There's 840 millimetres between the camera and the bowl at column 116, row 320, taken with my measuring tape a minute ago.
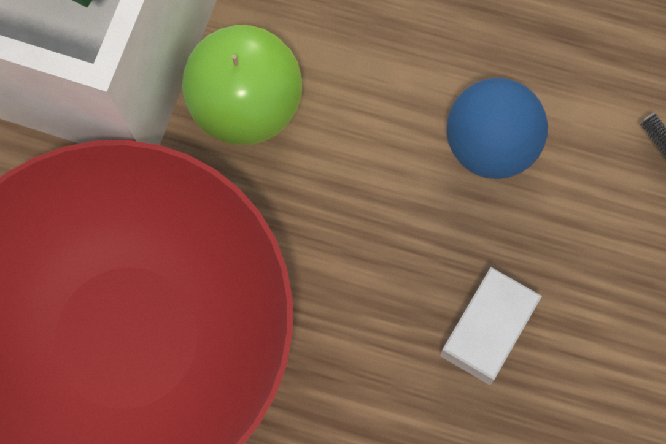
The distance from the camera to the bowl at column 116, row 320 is 840 millimetres.
